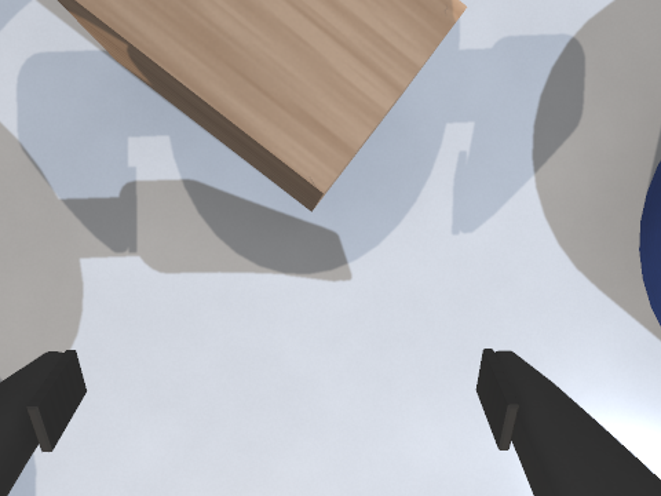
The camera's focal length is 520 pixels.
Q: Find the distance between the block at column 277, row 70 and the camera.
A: 10.1 cm.
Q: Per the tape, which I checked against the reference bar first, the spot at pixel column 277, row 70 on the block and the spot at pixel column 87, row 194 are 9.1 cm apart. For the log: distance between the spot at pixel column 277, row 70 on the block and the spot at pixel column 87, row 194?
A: 9.1 cm.
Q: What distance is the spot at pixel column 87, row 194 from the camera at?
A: 16.1 cm.
